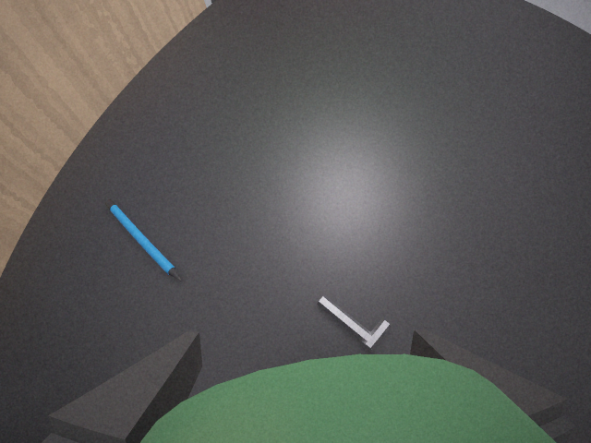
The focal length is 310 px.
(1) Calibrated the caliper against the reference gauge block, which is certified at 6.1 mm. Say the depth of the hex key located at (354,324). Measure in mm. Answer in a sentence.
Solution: It's roughly 213 mm from the lens.
